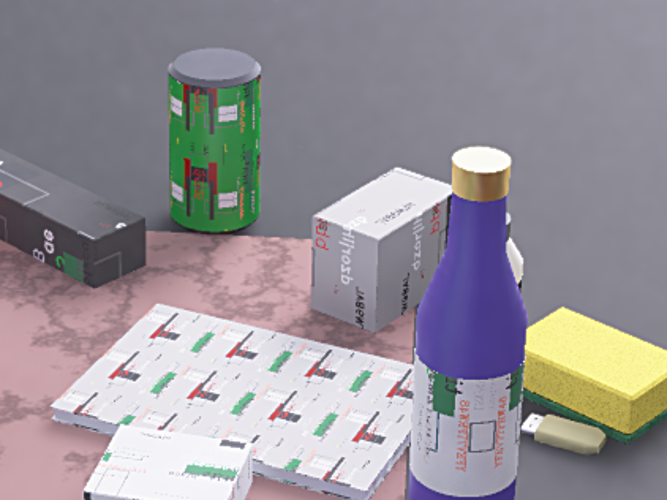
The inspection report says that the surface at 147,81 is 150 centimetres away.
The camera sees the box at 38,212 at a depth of 123.8 centimetres.
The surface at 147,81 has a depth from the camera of 150 centimetres.
